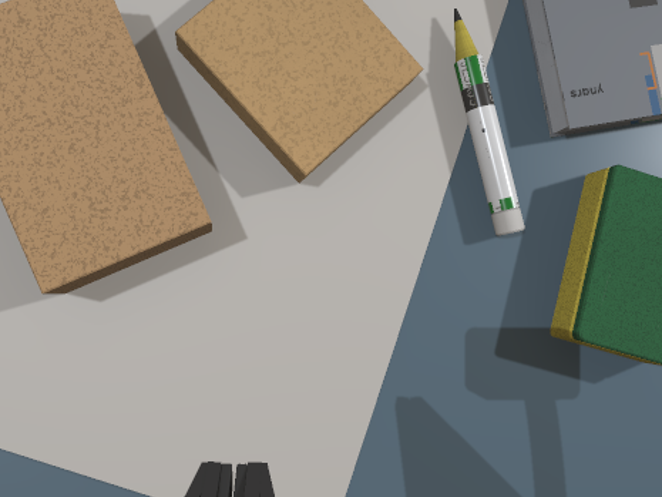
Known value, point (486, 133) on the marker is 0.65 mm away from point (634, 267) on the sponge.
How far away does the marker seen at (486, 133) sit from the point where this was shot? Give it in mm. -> 356 mm
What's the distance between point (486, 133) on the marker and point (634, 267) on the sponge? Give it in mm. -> About 112 mm, going by the photo. Is 0.65 mm a typo?
